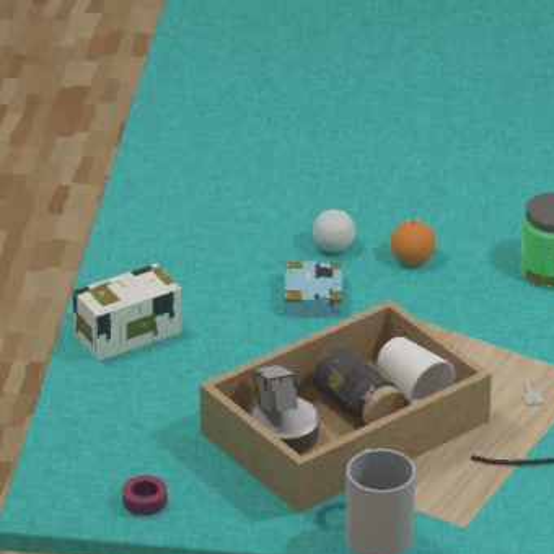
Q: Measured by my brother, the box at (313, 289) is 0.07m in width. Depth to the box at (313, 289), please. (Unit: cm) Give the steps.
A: True span = 7.0 cm (given)
Edges: (285, 288), (341, 288)
Span in the image = 341 − 285 = 56 px
Focal length ≈ 3310 px
Distance = focal length × true span ÷ span in the image = 3310 × 7.0 ÷ 56 = 413.8 cm
